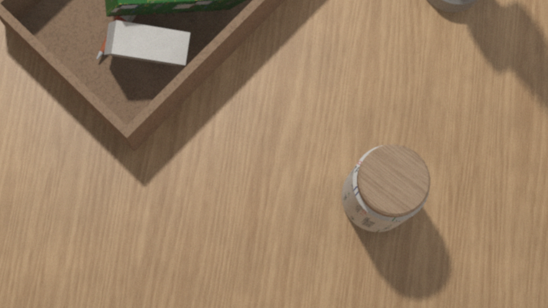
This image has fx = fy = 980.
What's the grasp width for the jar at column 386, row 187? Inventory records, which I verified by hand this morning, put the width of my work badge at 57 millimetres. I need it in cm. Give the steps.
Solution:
Distance: about 88.8 cm
Edge pixels: (358, 161), (412, 215)
Apparent span = sqrt((412 - 358)^2 + (215 - 161)^2) = 76 px
Physical span = distance * apparent span / focal length = 88.8 * 76 / 980 = 6.9 cm
